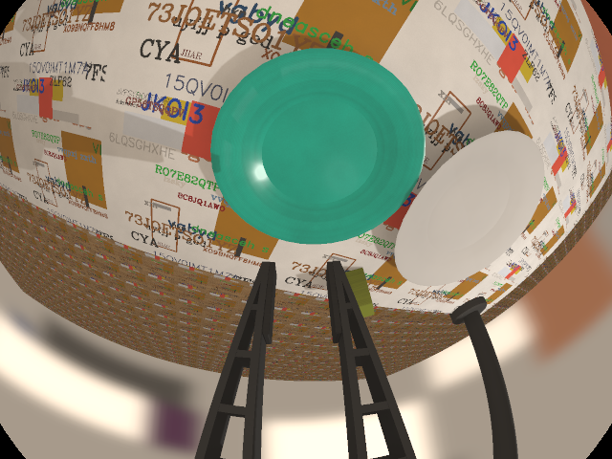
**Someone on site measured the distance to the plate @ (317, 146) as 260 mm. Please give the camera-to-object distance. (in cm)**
That's given as 26 centimetres.

